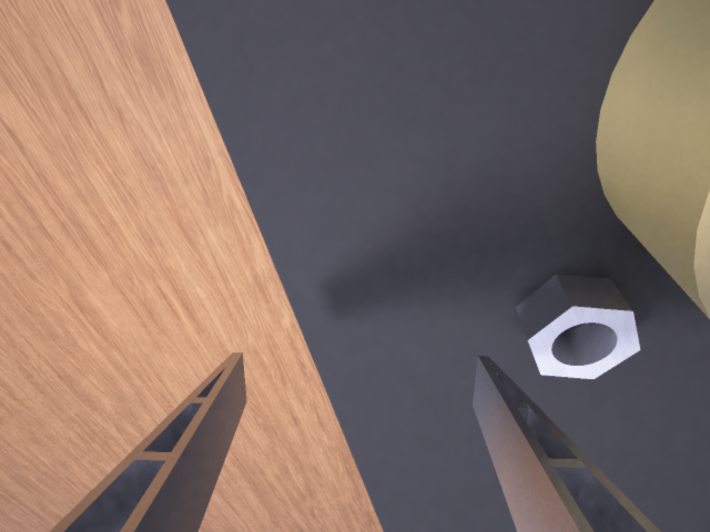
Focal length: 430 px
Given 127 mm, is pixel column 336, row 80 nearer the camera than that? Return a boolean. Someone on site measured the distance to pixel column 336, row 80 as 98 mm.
true
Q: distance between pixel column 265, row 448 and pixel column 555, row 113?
1331 mm
